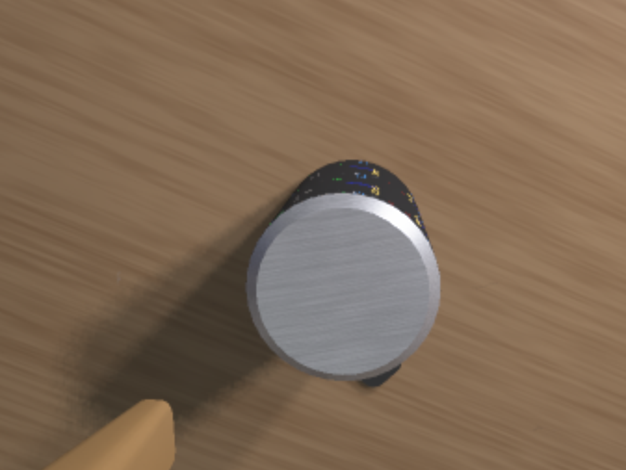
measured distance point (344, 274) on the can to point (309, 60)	0.142 m
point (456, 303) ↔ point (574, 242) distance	0.066 m
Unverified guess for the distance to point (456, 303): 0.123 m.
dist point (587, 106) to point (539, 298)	0.095 m
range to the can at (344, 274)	0.247 m
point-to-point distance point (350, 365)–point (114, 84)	0.19 m
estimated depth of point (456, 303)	0.371 m
